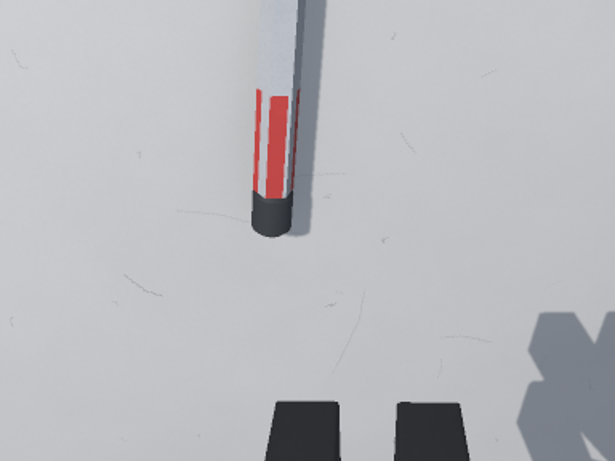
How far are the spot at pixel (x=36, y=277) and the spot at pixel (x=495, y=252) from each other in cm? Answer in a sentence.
Measured point to point, the spot at pixel (x=36, y=277) and the spot at pixel (x=495, y=252) are 12 cm apart.
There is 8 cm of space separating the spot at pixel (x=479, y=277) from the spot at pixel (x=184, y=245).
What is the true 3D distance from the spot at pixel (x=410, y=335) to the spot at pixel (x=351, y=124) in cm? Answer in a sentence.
As the crow flies, the spot at pixel (x=410, y=335) to the spot at pixel (x=351, y=124) is 7 cm.
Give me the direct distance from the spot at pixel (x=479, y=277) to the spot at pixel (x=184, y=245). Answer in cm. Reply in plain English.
Straight-line distance, the spot at pixel (x=479, y=277) to the spot at pixel (x=184, y=245): 8 cm.
